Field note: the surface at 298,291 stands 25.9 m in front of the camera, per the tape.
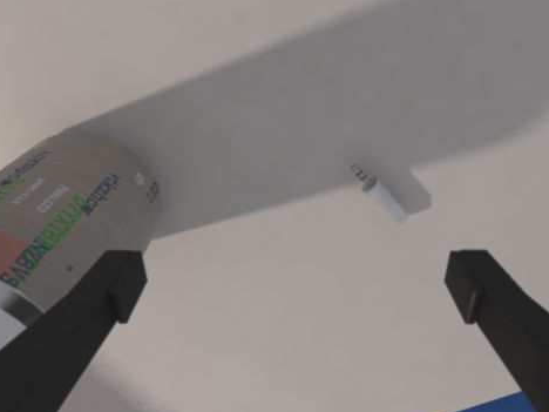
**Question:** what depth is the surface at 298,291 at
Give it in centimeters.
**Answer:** That 25.9 m doesn't fit this picture. I'd estimate 25.9 centimetres.

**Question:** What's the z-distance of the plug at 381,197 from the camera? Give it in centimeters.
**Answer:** 21 centimetres.

